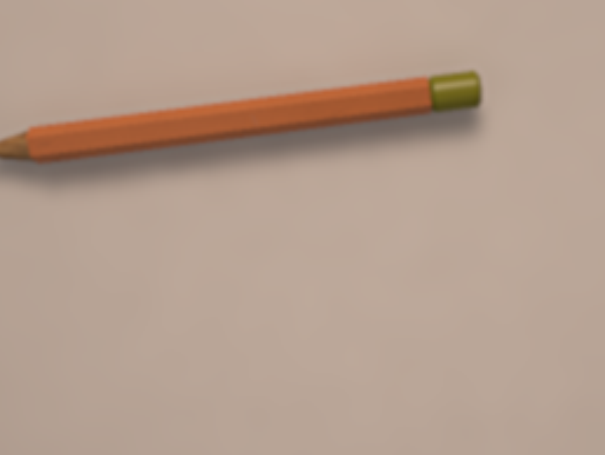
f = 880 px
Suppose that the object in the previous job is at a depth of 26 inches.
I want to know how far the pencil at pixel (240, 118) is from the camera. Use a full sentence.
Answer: The pencil at pixel (240, 118) has a depth from the camera of 8 inches.
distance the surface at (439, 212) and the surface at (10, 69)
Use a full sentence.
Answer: The surface at (439, 212) and the surface at (10, 69) are 4 inches apart.
